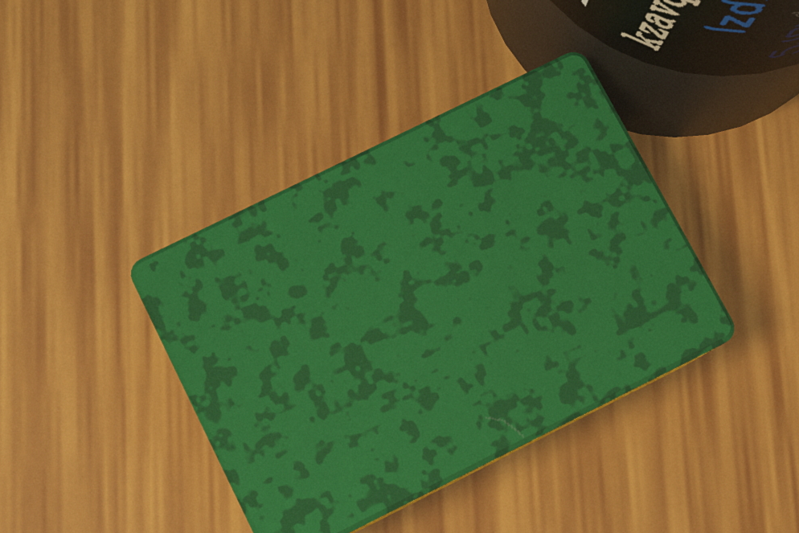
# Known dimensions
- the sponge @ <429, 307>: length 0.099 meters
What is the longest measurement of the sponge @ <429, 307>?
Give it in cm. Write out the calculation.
True span: about 9.9 cm, as given
There's nothing to calculate: the length is 9.9 cm.
